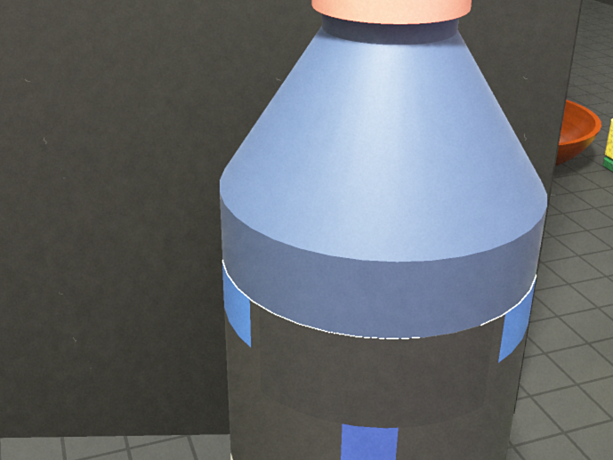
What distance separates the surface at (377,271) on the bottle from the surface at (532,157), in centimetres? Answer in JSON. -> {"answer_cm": 10}
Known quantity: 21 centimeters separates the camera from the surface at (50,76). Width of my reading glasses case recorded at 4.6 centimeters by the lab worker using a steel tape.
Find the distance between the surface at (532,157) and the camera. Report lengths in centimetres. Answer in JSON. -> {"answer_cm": 22.6}
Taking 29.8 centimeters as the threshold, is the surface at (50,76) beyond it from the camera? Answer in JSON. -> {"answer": false}
